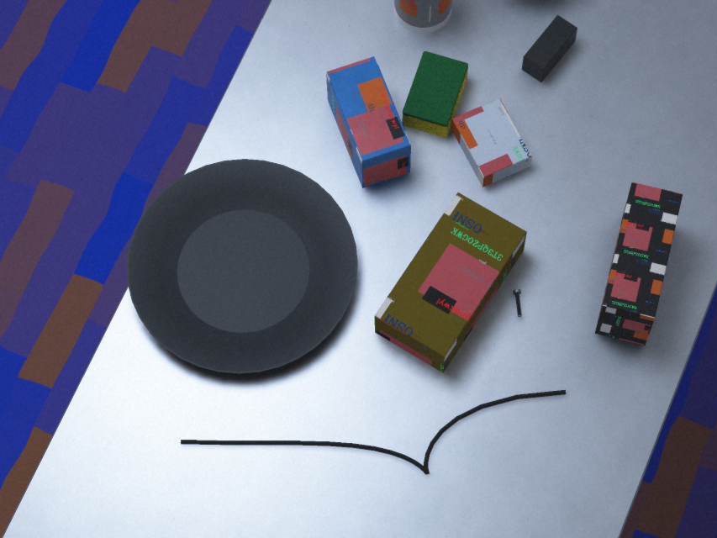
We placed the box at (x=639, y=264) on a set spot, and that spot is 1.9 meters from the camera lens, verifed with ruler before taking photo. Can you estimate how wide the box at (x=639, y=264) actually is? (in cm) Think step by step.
Depth = 190.0 cm, as given
Edge pixels: (613, 257), (665, 270)
Apparent size = √((665 - 613)² + (270 - 257)²) = 54 px
Focal length ≈ 2050 px
Real size = depth · apparent size / focal length = 190.0 · 54 / 2050 = 5.0 cm
